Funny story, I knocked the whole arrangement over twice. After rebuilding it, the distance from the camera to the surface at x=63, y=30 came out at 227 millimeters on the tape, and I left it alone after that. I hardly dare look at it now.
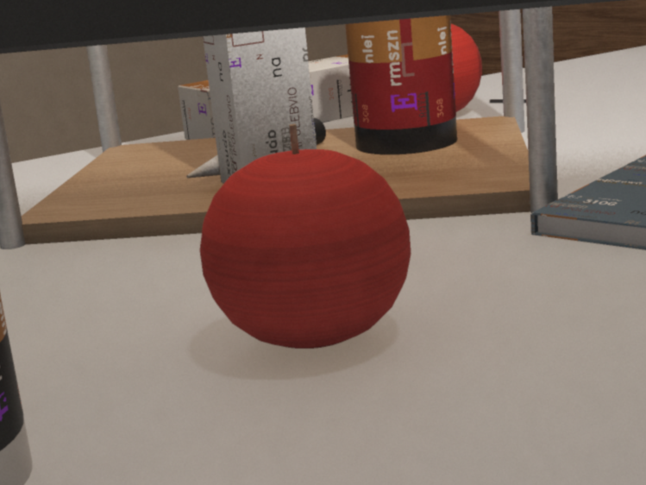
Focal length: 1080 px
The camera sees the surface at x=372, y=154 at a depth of 804 millimeters.
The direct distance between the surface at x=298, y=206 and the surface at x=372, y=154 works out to 361 millimeters.
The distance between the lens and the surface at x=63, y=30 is 227 millimeters.
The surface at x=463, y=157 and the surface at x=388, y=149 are 59 millimeters apart.
